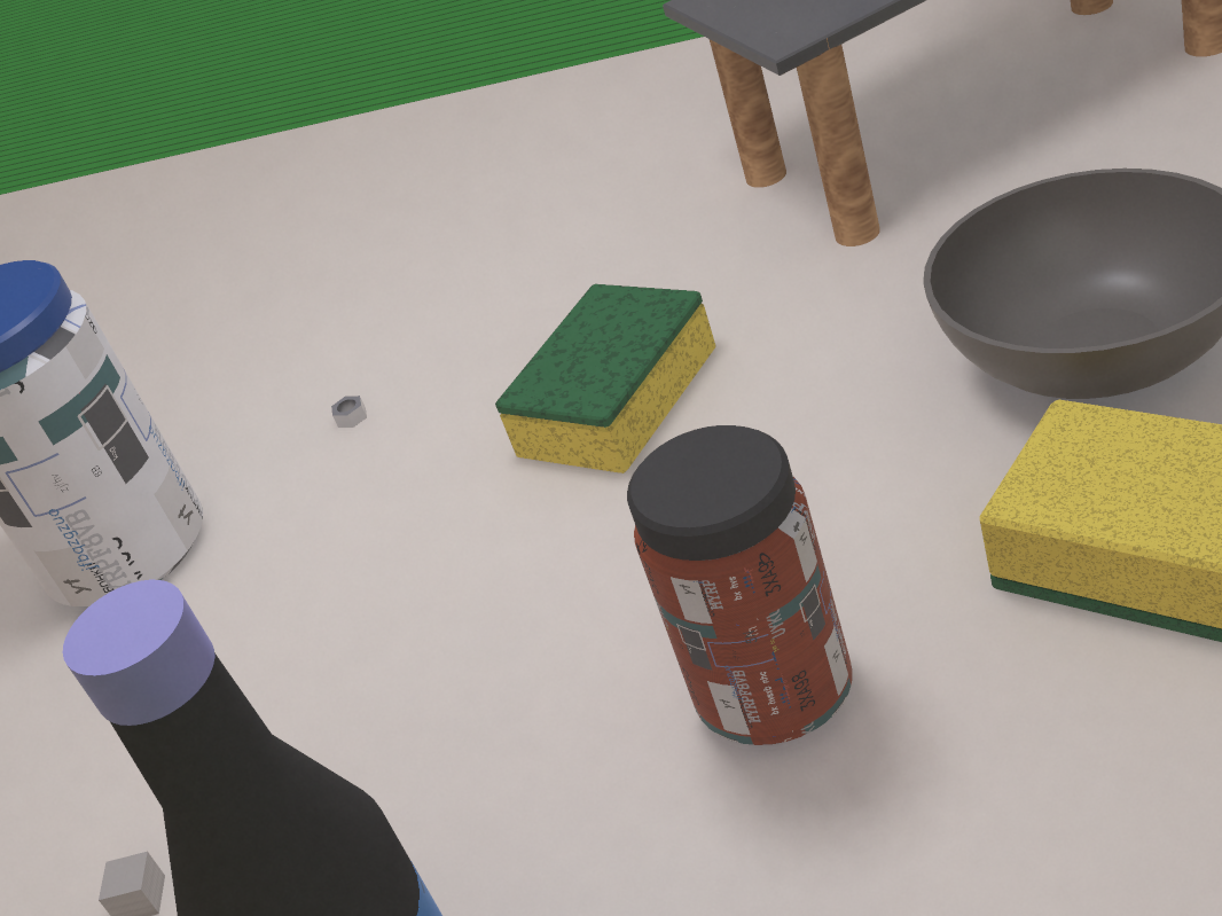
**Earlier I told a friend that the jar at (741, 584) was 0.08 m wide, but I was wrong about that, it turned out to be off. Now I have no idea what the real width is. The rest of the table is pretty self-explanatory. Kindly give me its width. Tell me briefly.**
Looks like 0.058 m.

